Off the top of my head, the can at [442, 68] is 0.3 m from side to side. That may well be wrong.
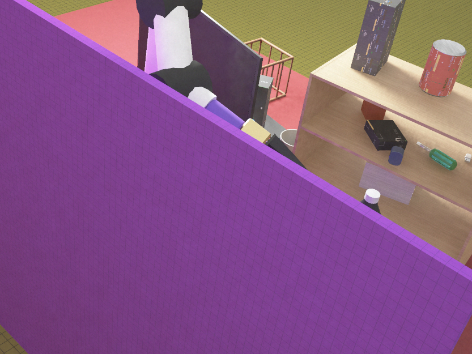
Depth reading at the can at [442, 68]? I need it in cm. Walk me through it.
True span ≈ 7.3 cm
Edges: (426, 62), (458, 74)
Span in pixels = sqrt((458 - 426)^2 + (74 - 62)^2) = 34 px
Focal length ≈ 650 px
Distance = focal length * true span / span in pixels = 650 * 7.3 / 34 = 139.6 cm
